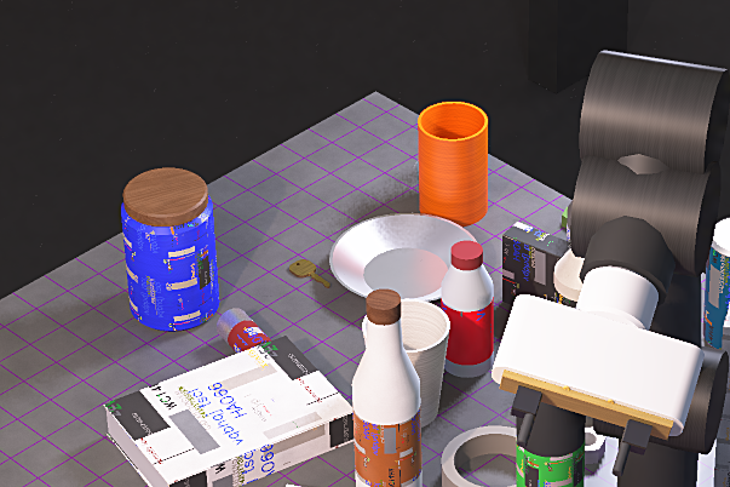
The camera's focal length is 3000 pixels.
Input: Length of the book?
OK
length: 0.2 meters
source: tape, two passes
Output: From what you told me, 0.2 meters.
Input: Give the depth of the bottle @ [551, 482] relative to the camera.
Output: That's 2.6 meters.
